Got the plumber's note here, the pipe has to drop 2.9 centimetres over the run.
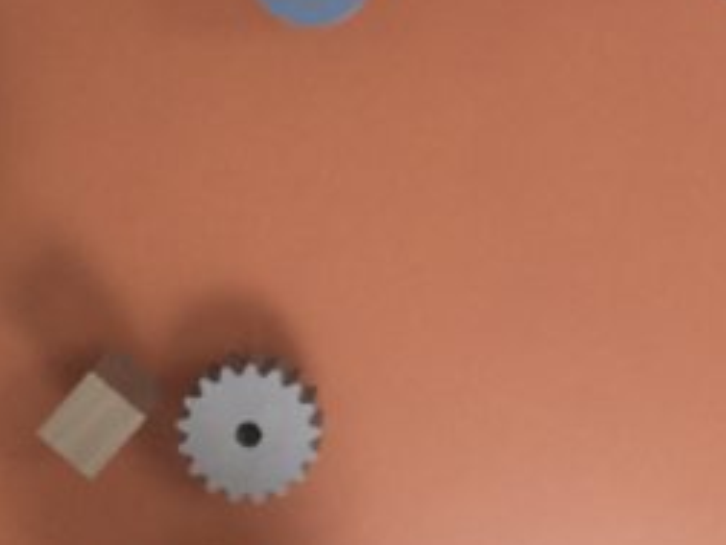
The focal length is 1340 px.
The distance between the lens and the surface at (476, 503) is 43.5 centimetres.
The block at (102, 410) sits 39.7 centimetres from the camera.
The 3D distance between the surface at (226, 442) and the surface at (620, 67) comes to 16.7 centimetres.
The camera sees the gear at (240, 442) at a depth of 41.5 centimetres.
